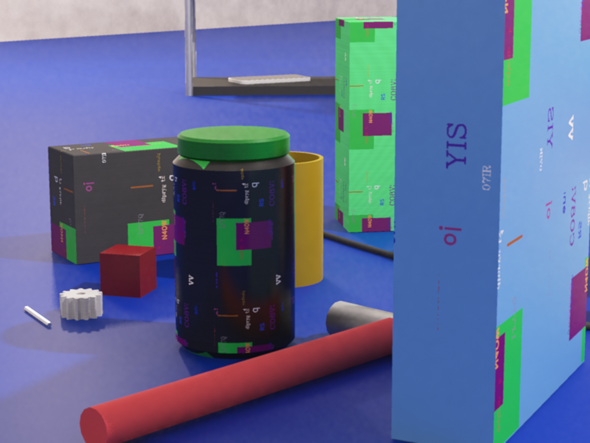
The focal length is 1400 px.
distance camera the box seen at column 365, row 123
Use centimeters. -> about 136.4 cm
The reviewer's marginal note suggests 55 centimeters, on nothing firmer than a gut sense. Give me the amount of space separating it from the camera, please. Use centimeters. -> about 136.4 cm
